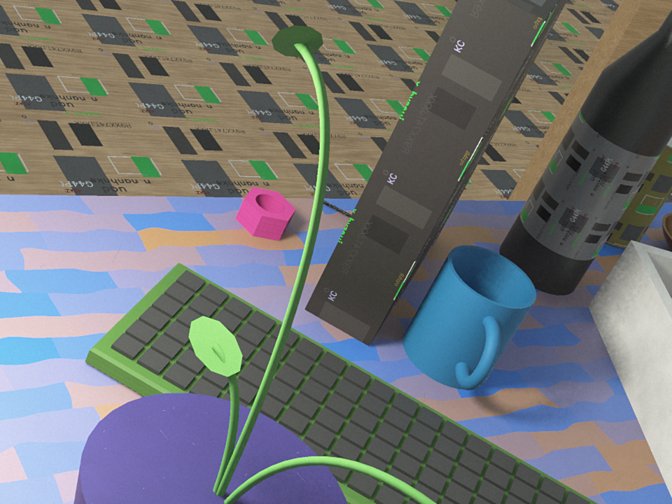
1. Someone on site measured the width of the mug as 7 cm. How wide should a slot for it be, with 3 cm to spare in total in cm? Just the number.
10
